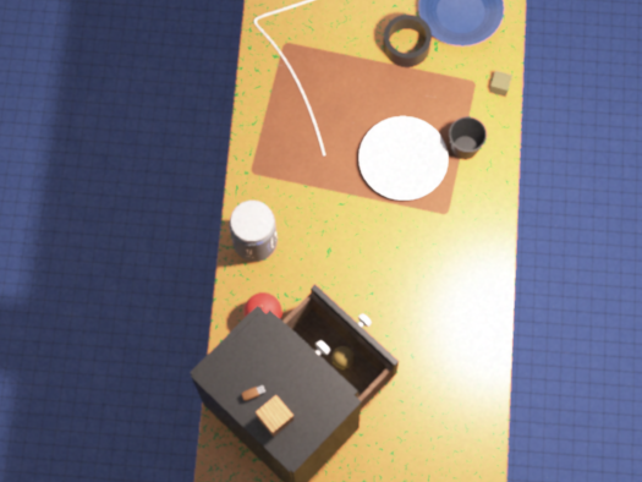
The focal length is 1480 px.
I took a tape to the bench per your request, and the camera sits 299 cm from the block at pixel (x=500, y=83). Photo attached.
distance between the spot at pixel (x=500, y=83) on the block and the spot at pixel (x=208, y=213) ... 95 cm
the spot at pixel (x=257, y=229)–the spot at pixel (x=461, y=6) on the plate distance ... 68 cm
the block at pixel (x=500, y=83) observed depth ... 299 cm
